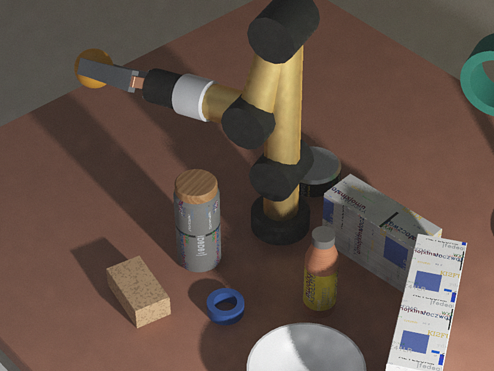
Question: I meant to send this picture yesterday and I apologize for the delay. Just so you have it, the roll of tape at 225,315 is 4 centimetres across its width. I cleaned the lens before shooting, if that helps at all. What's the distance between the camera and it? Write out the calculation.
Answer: True size = 4.0 cm (as stated)
Endpoints: (207, 306), (244, 306)
Size in pixels = 244 - 207 = 37 px
Focal length ≈ 1150 px
Depth = focal length * true size / size in pixels = 1150 * 4.0 / 37 = 124.3 cm
